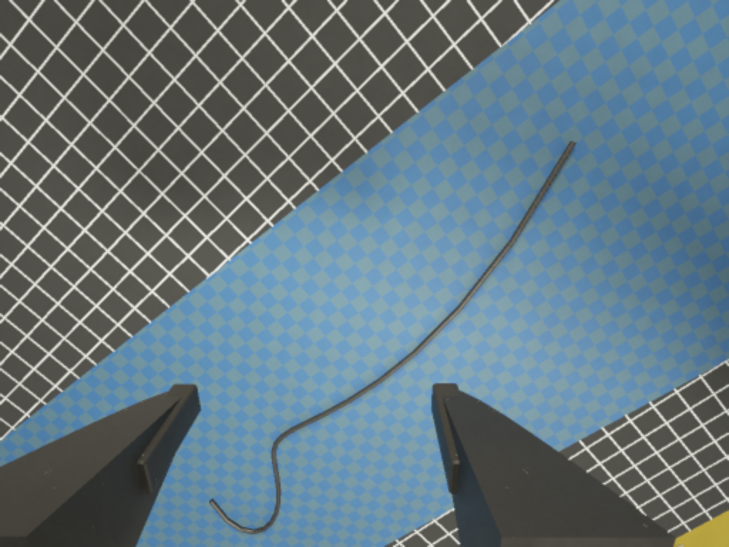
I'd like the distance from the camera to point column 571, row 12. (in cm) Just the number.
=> 19.7
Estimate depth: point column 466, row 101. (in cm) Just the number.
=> 21
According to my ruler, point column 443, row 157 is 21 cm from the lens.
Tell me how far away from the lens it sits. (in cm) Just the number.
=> 21
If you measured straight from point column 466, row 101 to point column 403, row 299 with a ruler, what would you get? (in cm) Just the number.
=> 10.8
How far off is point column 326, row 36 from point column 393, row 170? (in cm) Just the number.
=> 7
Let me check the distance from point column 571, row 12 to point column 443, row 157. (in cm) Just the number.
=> 8.5
